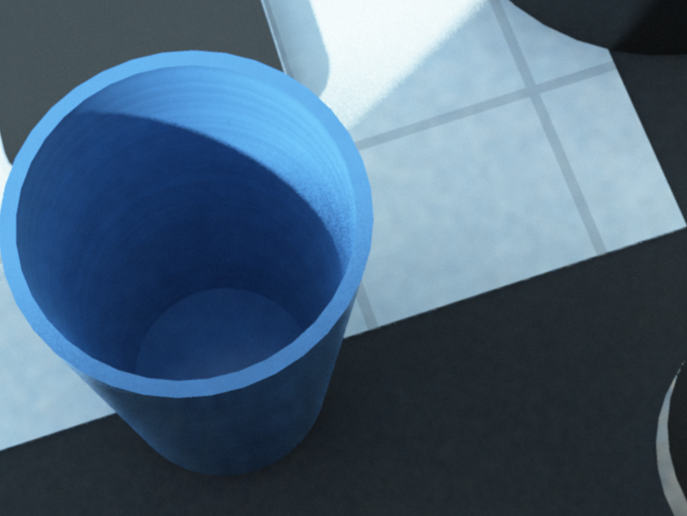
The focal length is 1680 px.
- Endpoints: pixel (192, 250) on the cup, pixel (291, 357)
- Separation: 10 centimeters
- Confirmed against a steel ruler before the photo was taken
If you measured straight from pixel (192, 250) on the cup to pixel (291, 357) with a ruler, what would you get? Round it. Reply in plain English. The Euclidean distance from pixel (192, 250) on the cup to pixel (291, 357) measures 10 centimeters.
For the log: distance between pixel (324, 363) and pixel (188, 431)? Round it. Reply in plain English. The straight-line distance between pixel (324, 363) and pixel (188, 431) is 3 centimeters.
